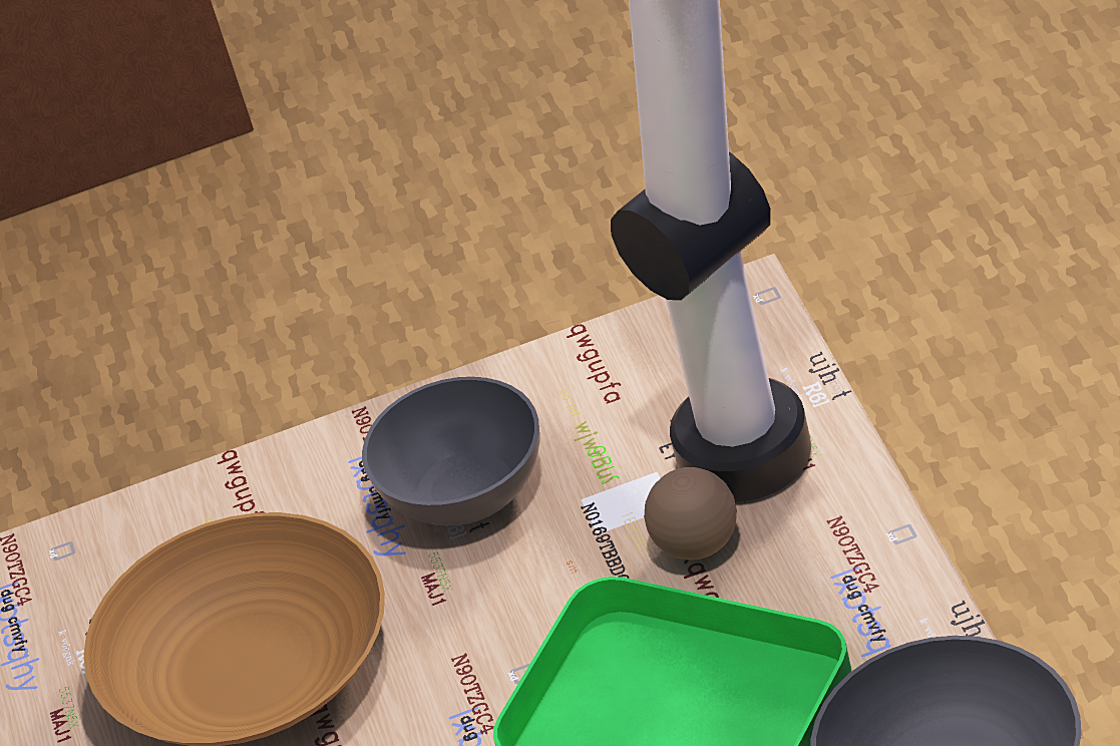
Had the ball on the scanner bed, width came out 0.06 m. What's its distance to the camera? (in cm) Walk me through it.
Actual span = 6.0 cm (as stated)
Opposite edges: (657, 481), (722, 545)
Span in pixels = √((722 − 657)² + (545 − 481)²) = 91 px
Focal length ≈ 3570 px
Depth = focal length × actual span / span in pixels = 3570 × 6.0 / 91 = 235.4 cm
